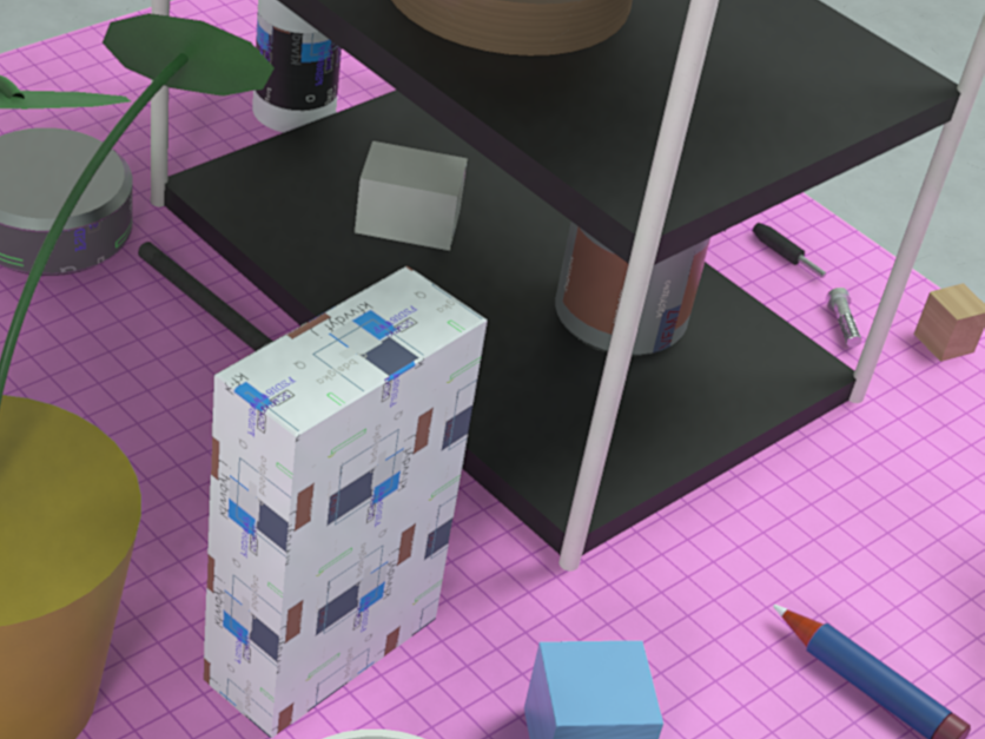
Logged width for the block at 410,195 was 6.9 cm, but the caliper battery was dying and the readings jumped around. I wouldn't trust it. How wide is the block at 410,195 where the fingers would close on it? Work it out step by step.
Distance from the camera ≈ 93.1 cm
Edges: (359, 186), (460, 204)
Size in pixels = √((460 − 359)² + (204 − 186)²) = 103 px
Focal length ≈ 1870 px
Actual size = distance from the camera × size in pixels / focal length = 93.1 × 103 / 1870 = 5.1 cm
